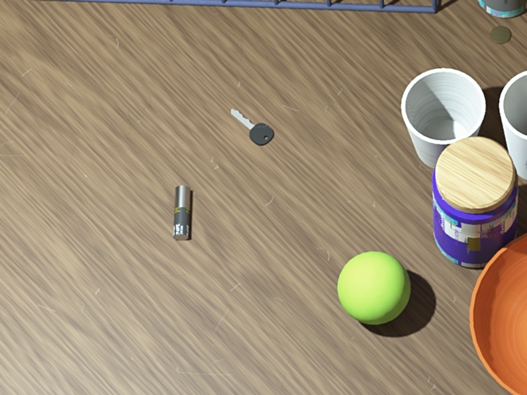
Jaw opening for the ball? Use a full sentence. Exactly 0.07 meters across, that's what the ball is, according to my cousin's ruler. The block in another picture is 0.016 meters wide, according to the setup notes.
The ball has a width of 0.07 meters.
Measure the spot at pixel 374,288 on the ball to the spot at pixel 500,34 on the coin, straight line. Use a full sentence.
Going straight from the spot at pixel 374,288 on the ball to the spot at pixel 500,34 on the coin covers 0.34 meters.
